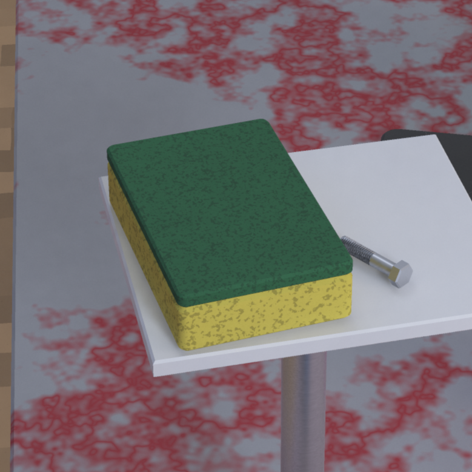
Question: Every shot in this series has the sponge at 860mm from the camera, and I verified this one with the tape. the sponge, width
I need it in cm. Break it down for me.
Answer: Depth ≈ 86.0 cm (your figure)
Edge pixels: (133, 251), (323, 211)
Apparent size = √((323 - 133)² + (251 - 211)²) = 194 px
Focal length ≈ 2040 px
Physical size = depth · apparent size / focal length = 86.0 · 194 / 2040 = 8.2 cm
